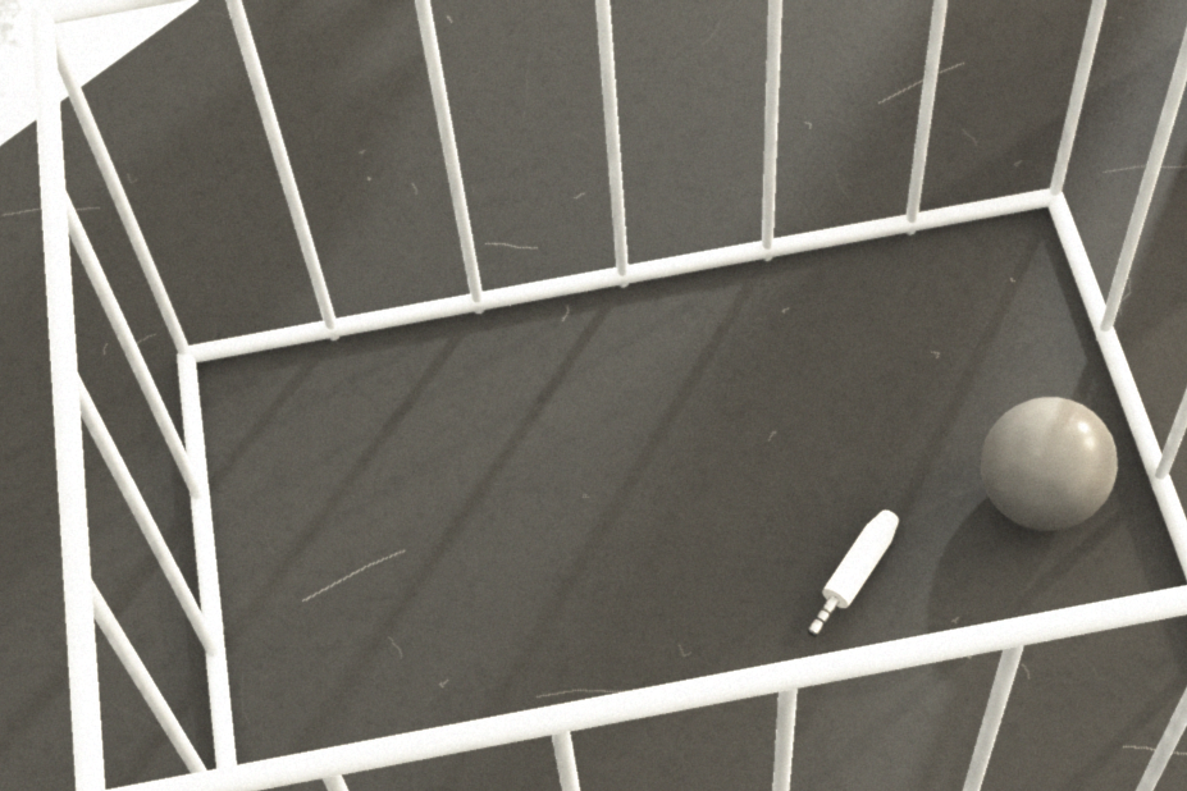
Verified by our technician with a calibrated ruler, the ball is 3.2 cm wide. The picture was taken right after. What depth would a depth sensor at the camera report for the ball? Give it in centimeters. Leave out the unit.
47.1
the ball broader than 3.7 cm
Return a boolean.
False
